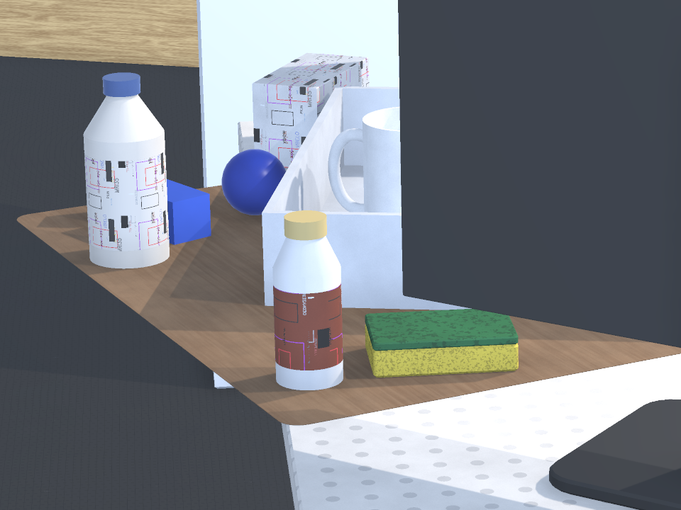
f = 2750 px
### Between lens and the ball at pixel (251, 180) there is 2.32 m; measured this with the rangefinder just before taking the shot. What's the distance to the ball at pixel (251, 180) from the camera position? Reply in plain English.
The ball at pixel (251, 180) sits 2.32 m from the camera.

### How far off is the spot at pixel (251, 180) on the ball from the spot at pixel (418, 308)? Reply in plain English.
Straight-line distance, the spot at pixel (251, 180) on the ball to the spot at pixel (418, 308): 0.28 m.

